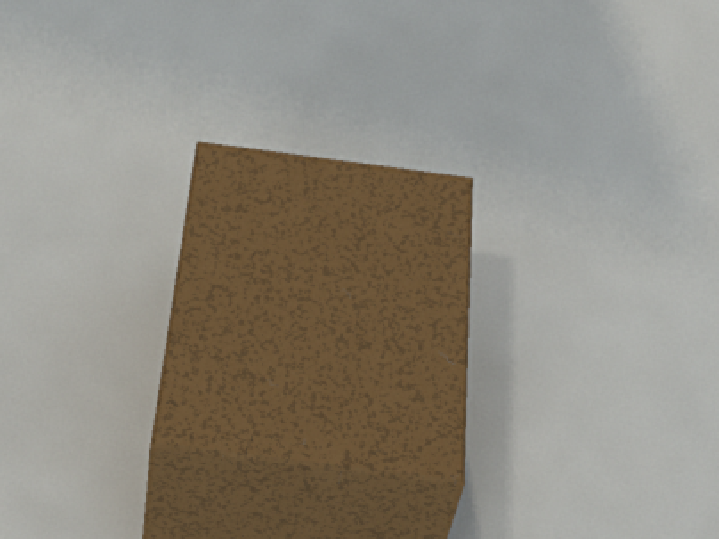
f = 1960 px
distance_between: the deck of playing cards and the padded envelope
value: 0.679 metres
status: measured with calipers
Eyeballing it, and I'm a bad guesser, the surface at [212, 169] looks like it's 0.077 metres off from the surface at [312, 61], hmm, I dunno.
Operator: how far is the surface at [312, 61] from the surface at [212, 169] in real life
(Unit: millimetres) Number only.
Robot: 105
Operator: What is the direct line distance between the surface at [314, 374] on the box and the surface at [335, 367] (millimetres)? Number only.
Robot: 5
